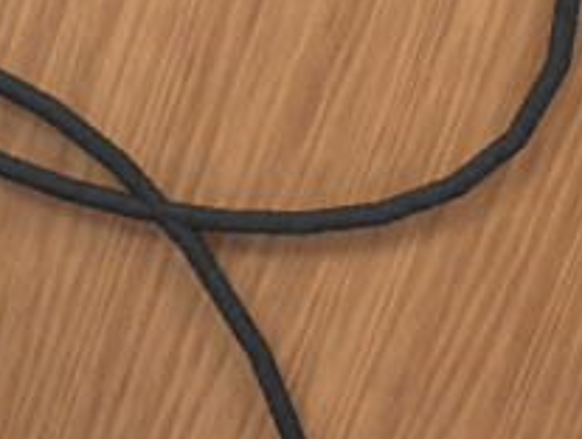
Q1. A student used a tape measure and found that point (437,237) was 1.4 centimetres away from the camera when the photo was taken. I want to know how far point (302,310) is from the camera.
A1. 22.2 centimetres

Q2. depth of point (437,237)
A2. I think there's been a mix-up: it looks like 21.8 centimetres, not 1.4 centimetres.

